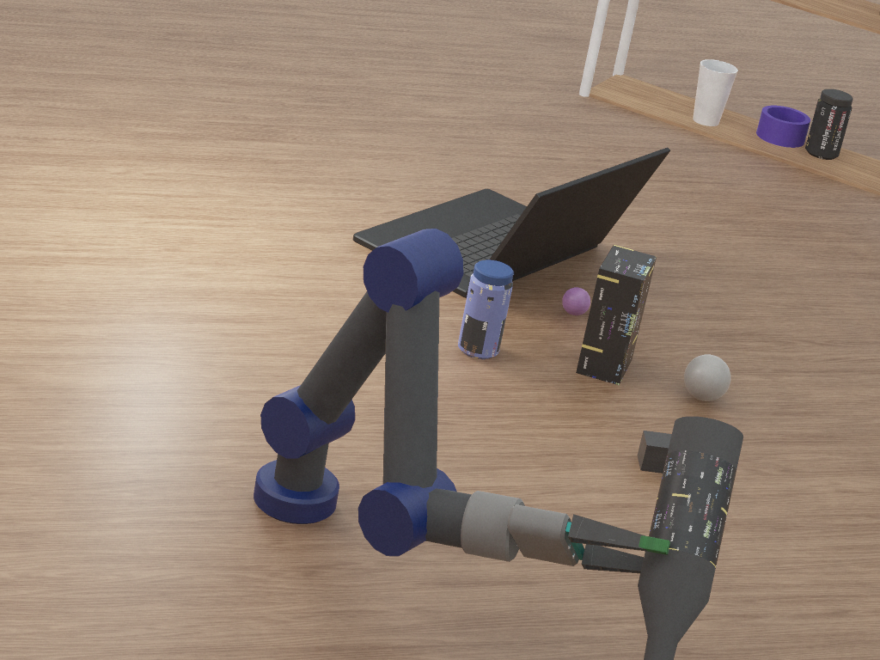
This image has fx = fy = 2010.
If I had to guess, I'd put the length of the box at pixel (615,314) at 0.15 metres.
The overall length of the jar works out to 0.14 metres.
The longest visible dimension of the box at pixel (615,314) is 0.19 metres.
